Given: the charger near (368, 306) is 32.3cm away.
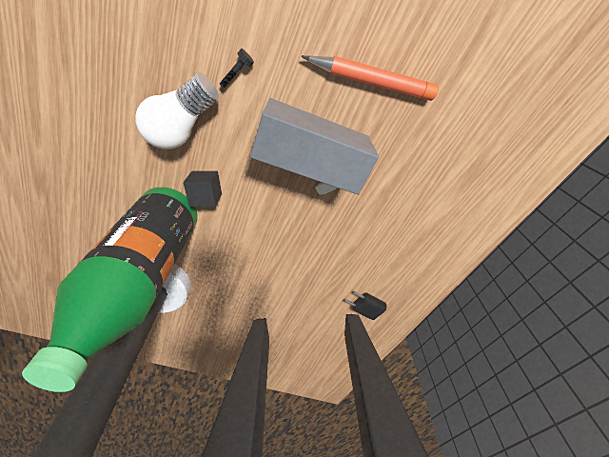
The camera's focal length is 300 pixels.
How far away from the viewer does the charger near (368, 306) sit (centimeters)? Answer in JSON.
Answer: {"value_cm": 32.3}
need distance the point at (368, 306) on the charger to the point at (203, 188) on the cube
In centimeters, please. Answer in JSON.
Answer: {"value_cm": 20.6}
